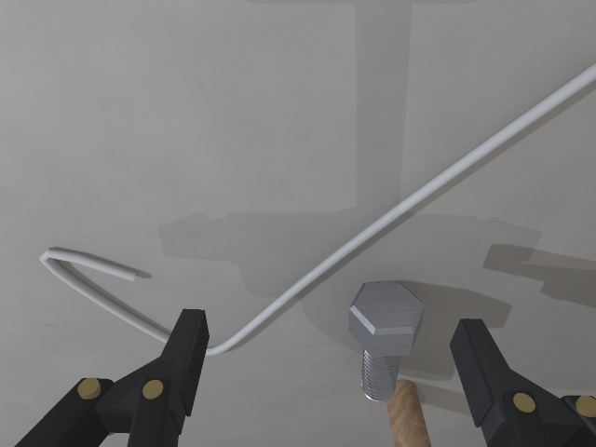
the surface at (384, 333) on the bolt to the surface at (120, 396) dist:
11.5cm.
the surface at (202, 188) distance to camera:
16.6cm.
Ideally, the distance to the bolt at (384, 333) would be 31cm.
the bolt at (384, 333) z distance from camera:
17.8cm.
